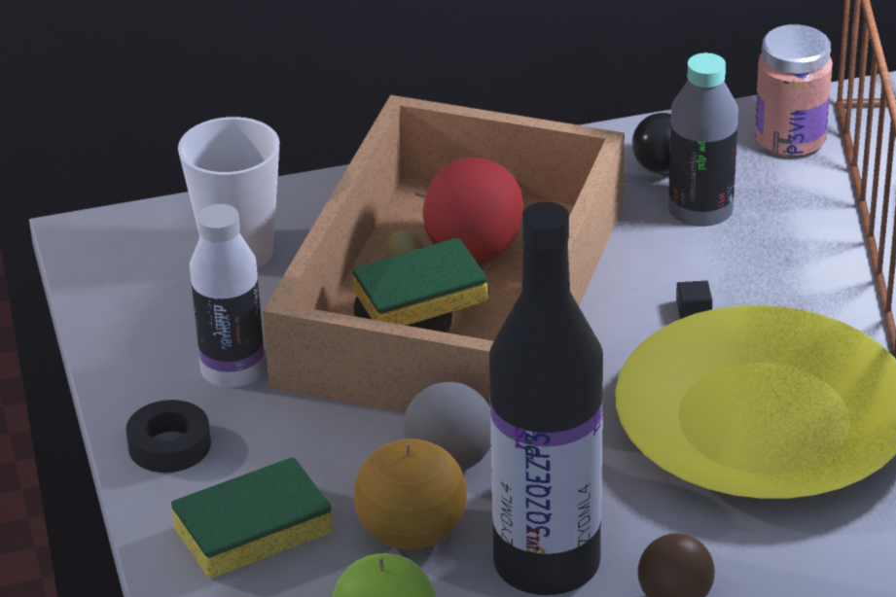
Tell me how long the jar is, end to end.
0.11m
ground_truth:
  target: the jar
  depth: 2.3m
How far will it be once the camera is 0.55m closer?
1.75m
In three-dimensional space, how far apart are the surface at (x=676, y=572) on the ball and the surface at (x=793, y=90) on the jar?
0.57m
